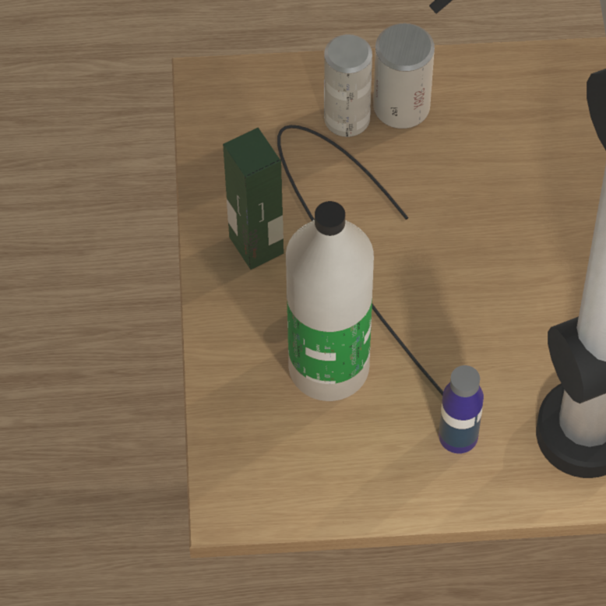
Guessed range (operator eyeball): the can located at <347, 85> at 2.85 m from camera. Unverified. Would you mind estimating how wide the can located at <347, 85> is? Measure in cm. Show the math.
Depth ≈ 251.3 cm
Edge pixels: (324, 85), (371, 85)
Apparent size = 371 - 324 = 47 px
Focal length ≈ 2250 px
Physical size = depth · apparent size / focal length = 251.3 · 47 / 2250 = 5.2 cm
